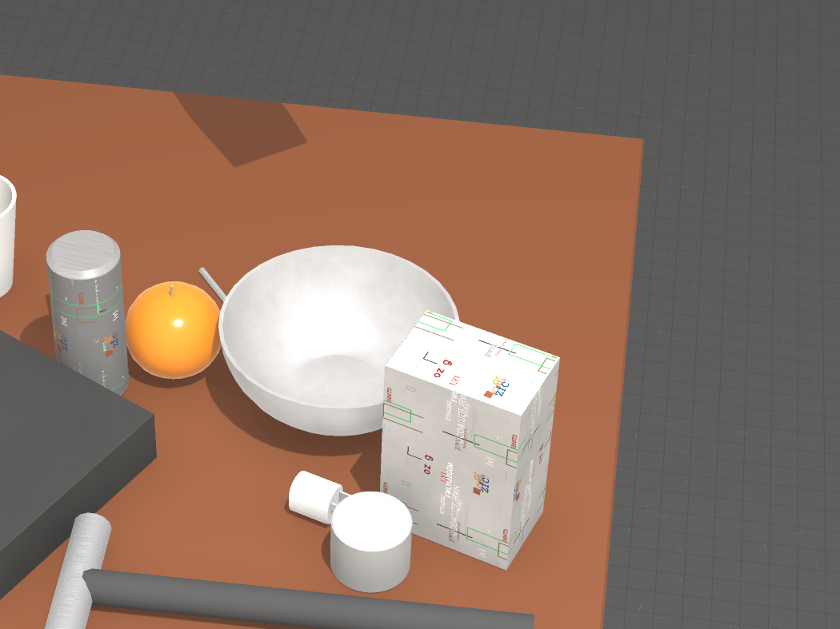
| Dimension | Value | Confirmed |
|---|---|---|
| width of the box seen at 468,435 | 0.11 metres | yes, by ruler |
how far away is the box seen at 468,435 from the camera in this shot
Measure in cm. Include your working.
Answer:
Actual size ≈ 11.0 cm, as given
Endpoints: (382, 431), (548, 449)
Apparent size = √((548 − 382)² + (449 − 431)²) = 167 px
Focal length ≈ 2240 px
Depth = focal length × actual size ÷ apparent size = 2240 × 11.0 ÷ 167 = 147.5 cm
